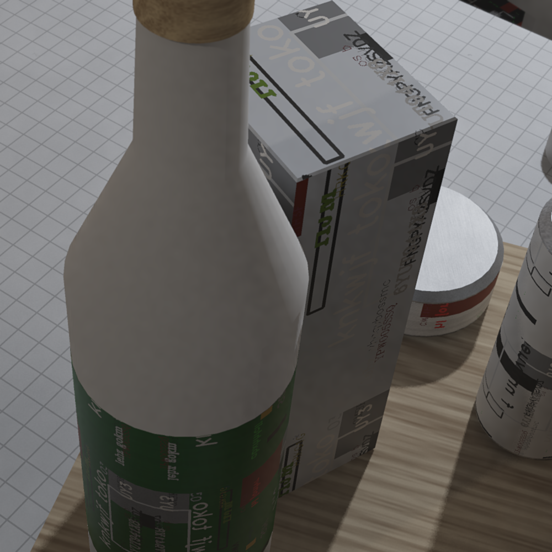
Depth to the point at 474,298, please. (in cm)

The point at 474,298 sits about 57.1 cm away.

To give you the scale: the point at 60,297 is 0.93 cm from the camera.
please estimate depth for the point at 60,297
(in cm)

It looks closer to 58.7 cm, so I'd double-check that 0.93 cm.

